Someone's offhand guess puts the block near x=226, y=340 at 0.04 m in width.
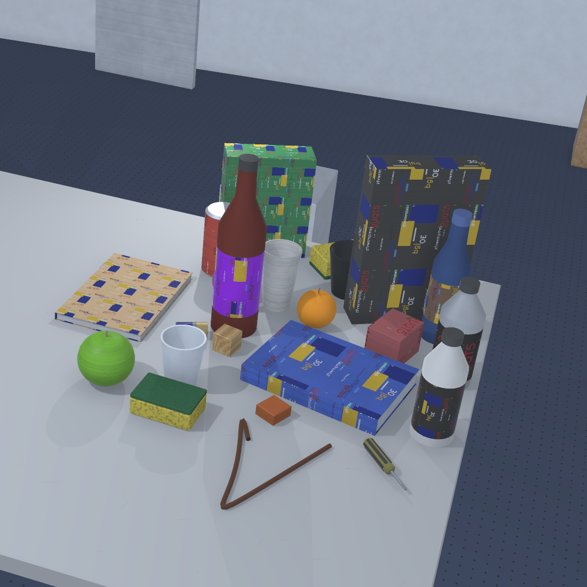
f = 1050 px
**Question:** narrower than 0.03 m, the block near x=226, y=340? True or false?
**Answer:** False.

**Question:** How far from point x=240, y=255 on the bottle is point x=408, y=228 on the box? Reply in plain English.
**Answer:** As the crow flies, point x=408, y=228 on the box to point x=240, y=255 on the bottle is 0.28 m.

